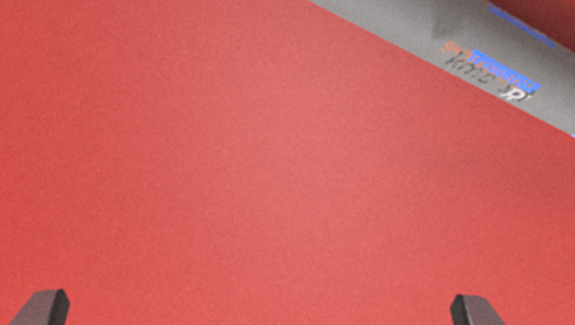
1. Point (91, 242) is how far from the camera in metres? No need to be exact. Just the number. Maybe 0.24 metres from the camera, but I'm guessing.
0.2
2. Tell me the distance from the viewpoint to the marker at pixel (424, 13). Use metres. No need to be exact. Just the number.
0.12
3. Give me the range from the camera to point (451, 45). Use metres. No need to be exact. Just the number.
0.12
